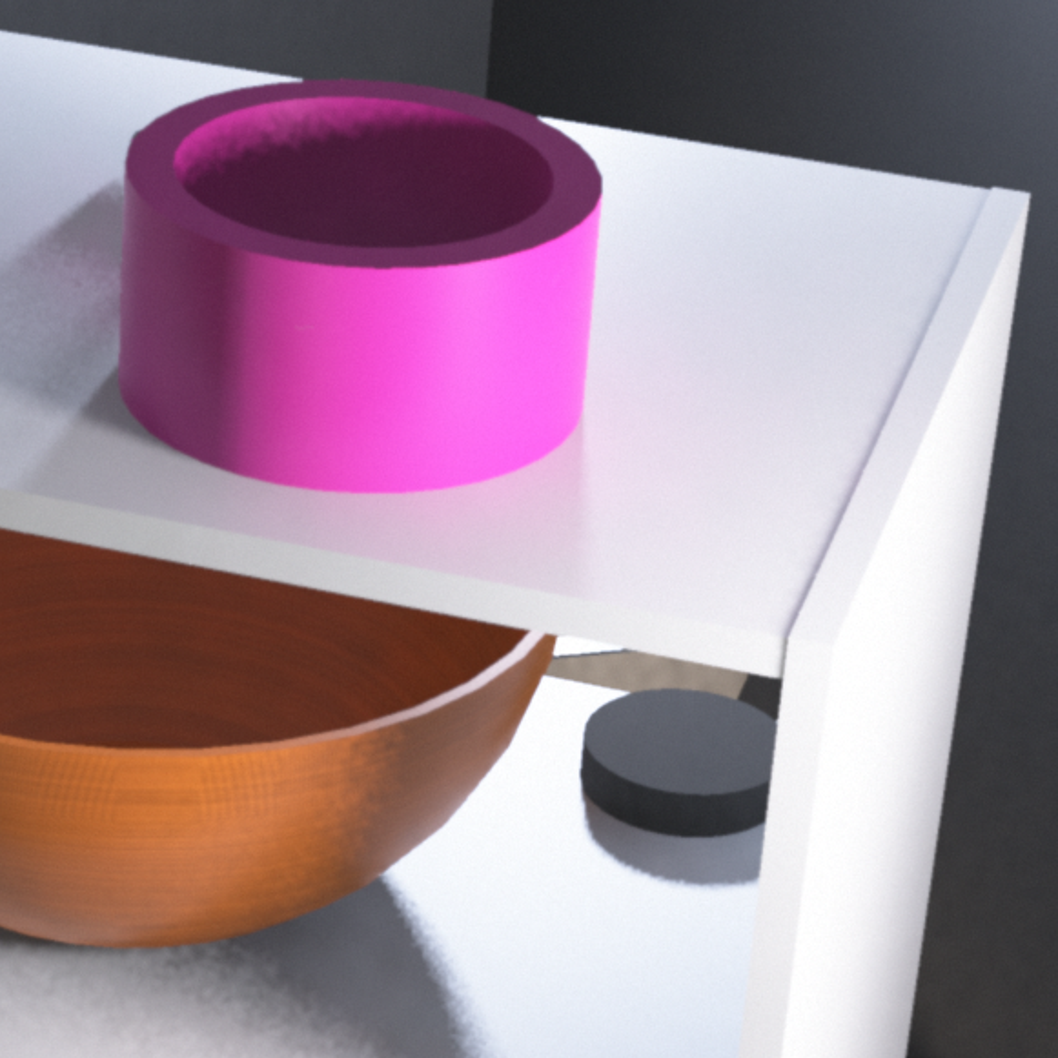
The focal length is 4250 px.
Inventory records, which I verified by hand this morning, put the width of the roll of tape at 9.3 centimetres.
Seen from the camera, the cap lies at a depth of 100.9 centimetres.
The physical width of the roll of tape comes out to 9.3 centimetres.
